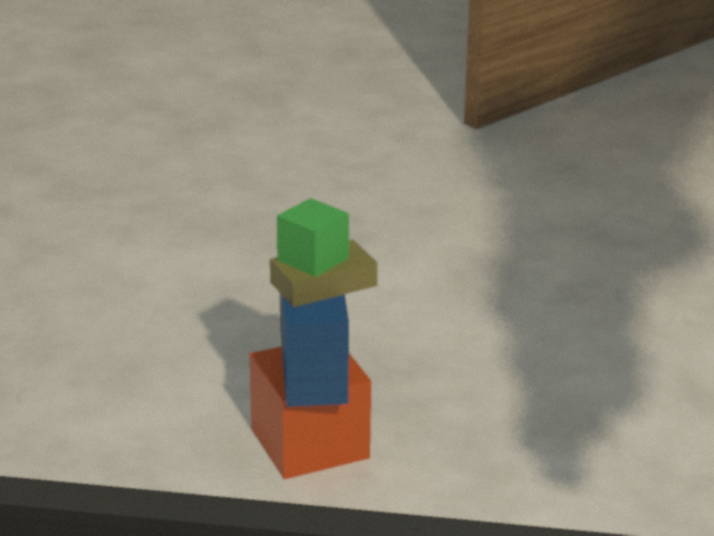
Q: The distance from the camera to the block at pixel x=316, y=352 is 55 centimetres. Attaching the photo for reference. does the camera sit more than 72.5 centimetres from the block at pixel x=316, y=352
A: No.
